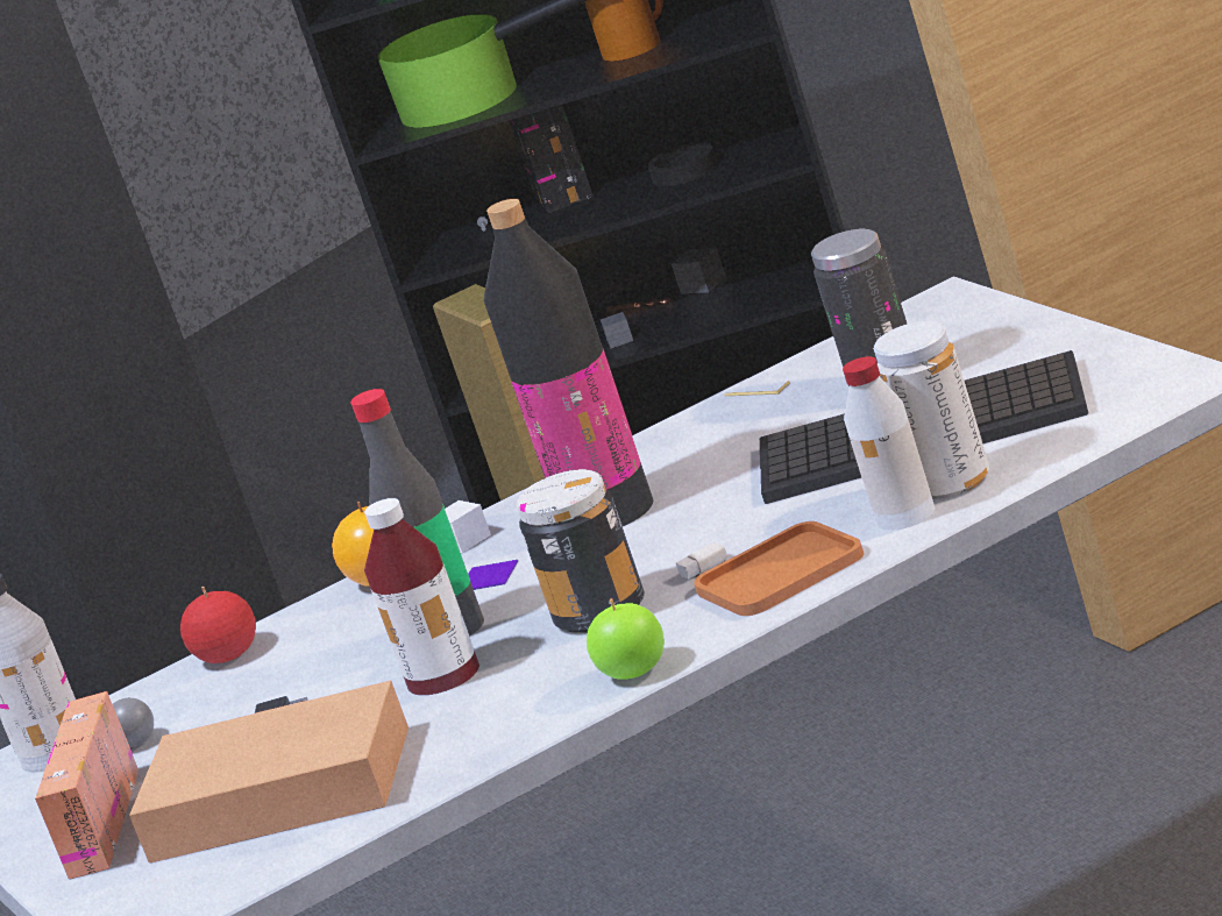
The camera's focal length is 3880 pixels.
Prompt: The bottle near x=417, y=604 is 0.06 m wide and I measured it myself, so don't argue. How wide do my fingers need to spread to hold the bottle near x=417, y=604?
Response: 0.06 m

